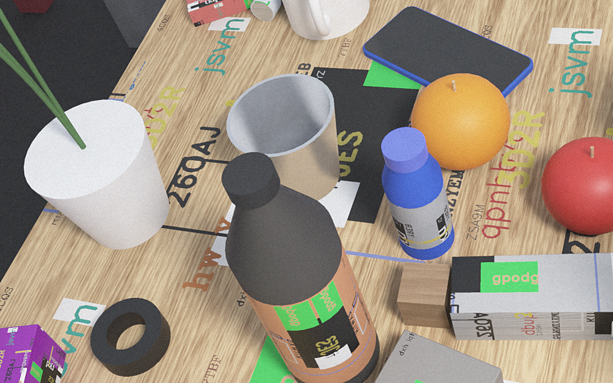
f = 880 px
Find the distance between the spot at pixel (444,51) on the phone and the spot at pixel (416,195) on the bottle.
around 22.5 centimetres
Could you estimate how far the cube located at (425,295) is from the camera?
around 60.8 centimetres
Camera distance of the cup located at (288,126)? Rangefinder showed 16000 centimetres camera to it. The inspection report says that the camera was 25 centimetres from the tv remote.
It looks closer to 74.5 centimetres, so I'd double-check that 16000 centimetres.
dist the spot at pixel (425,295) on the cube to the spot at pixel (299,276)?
around 13.7 centimetres
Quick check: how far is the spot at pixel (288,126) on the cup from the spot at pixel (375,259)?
around 14.4 centimetres
